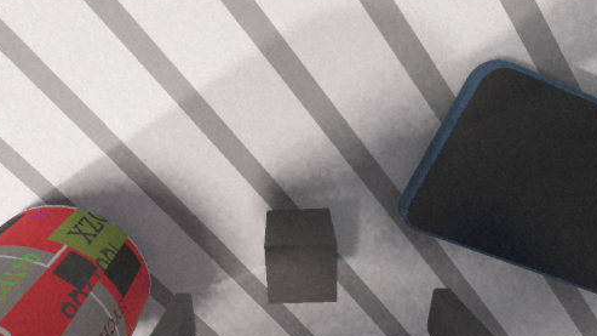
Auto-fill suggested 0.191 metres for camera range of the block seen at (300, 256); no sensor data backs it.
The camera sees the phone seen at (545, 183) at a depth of 0.161 metres.
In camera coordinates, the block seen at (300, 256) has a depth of 0.148 metres.
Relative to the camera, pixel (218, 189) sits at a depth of 0.166 metres.
